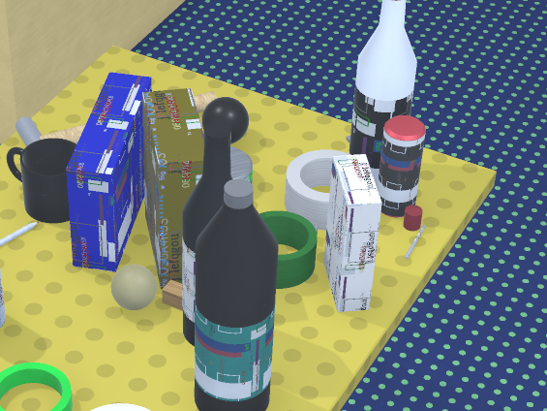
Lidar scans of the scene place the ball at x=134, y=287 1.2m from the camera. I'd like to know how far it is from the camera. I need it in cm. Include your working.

Distance from the camera ≈ 120.0 cm (your figure)
No estimate is needed, so the answer is 120.0 cm.
